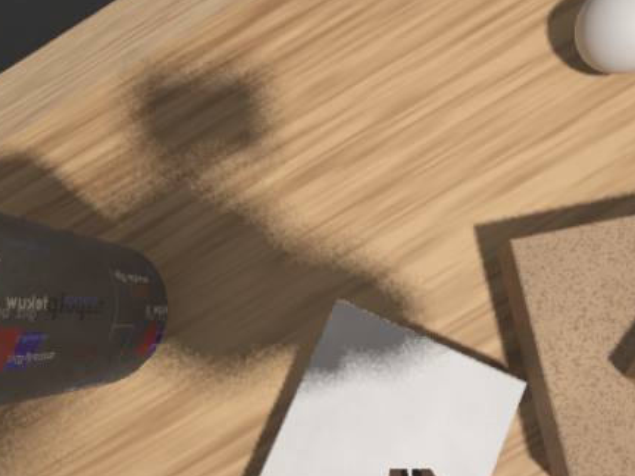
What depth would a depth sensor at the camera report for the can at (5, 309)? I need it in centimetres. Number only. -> 14.4
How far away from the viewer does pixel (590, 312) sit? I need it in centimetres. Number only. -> 17.9
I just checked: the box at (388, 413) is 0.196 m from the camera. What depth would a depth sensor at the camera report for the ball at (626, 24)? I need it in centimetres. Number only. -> 18.9
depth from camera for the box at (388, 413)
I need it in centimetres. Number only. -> 19.6
